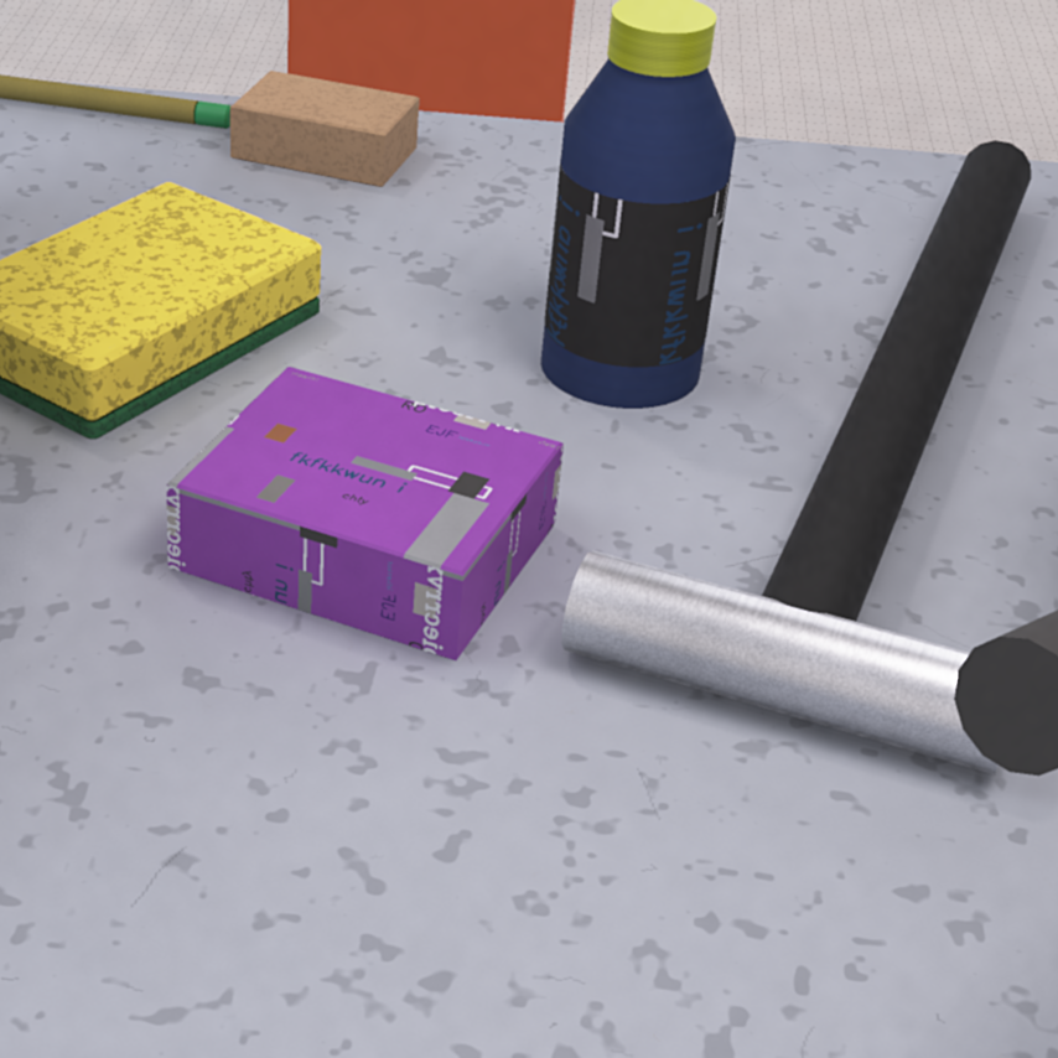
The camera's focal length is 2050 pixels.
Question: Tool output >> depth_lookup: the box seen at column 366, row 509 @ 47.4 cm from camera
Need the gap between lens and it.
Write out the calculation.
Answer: Distance ≈ 47.4 cm, as given
No estimate is needed, so the answer is 47.4 cm.
